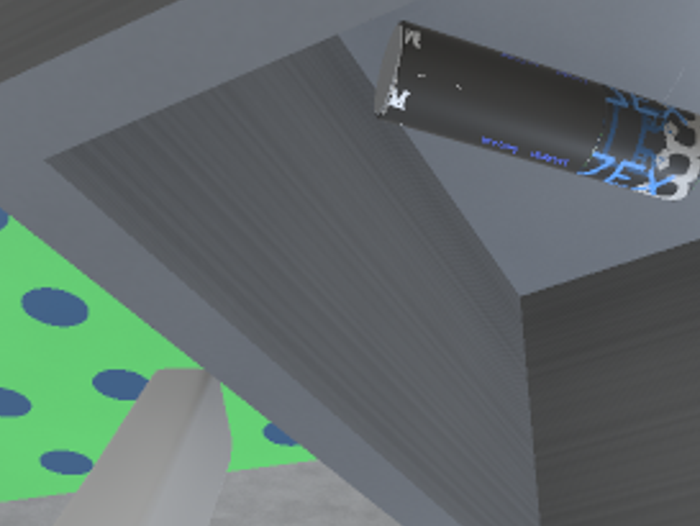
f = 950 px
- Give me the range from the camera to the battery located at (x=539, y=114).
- about 13.5 cm
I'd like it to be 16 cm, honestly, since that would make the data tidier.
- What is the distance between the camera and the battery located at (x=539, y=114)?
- about 13.5 cm
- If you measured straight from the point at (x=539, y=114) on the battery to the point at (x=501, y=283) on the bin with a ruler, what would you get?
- about 5 cm
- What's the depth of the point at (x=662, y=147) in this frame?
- about 13.9 cm
